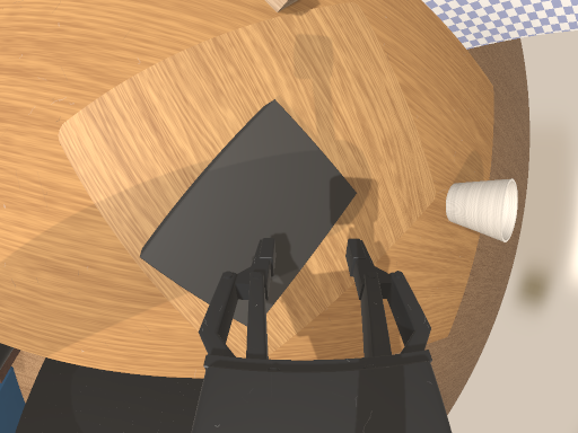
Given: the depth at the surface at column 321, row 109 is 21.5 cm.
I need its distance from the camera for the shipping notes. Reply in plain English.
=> The depth of the surface at column 321, row 109 is 21.5 cm.
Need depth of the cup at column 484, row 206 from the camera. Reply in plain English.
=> The cup at column 484, row 206 is at a depth of 26.1 cm.
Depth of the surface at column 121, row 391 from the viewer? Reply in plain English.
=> The surface at column 121, row 391 has a depth from the camera of 43.5 cm.
